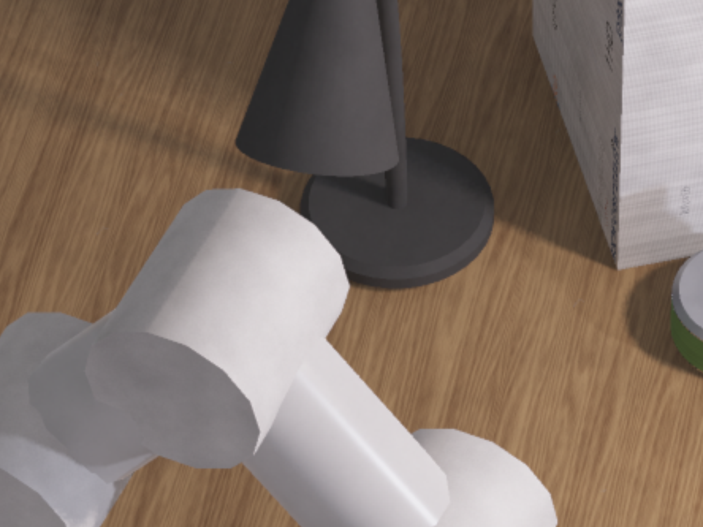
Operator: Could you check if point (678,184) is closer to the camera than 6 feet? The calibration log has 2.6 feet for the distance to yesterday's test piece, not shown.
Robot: No.
